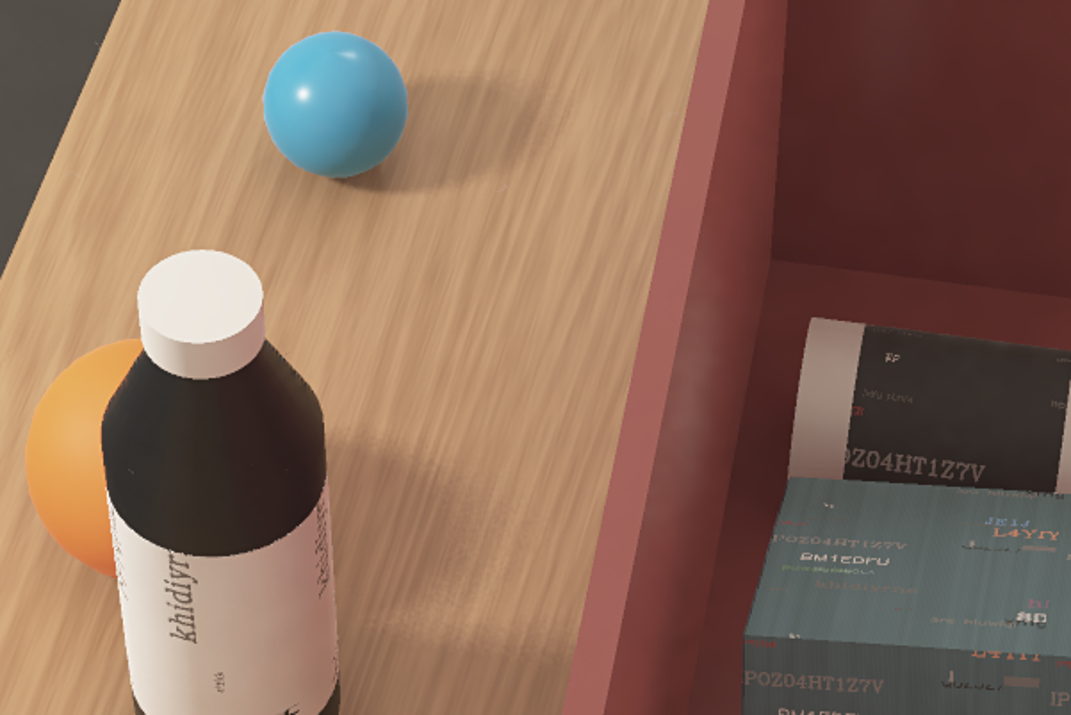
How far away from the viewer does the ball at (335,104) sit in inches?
roughly 48.5 inches
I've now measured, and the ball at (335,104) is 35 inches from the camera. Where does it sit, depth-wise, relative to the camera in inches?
35 inches
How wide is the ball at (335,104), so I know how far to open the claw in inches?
roughly 1.2 inches
